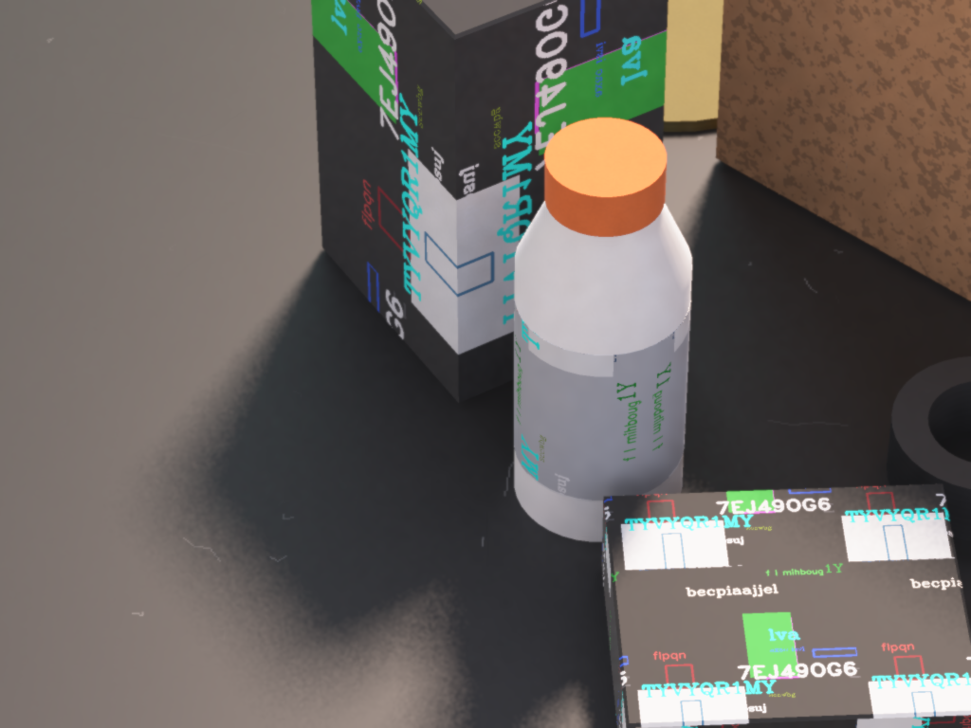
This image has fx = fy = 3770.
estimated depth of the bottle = 93.6 centimeters
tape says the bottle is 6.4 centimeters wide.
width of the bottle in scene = 6.4 centimeters
